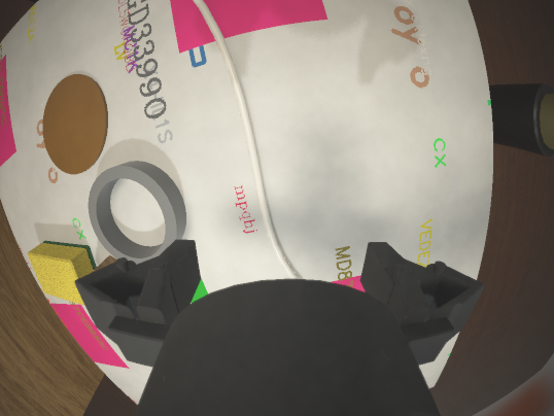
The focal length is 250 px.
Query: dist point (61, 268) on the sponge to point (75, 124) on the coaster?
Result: 15.7 cm
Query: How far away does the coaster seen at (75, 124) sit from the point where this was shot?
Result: 17.5 cm
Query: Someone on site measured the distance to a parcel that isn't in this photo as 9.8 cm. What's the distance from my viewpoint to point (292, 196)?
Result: 20.4 cm
